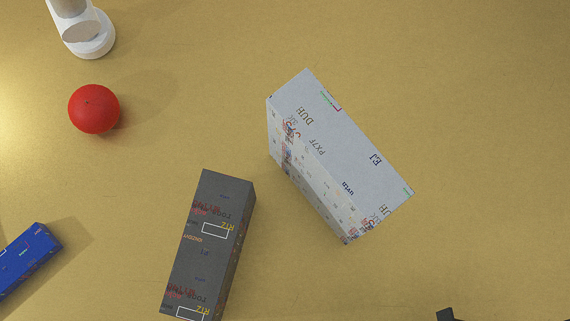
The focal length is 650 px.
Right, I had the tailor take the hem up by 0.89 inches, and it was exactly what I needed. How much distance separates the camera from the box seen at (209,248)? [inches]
32.7

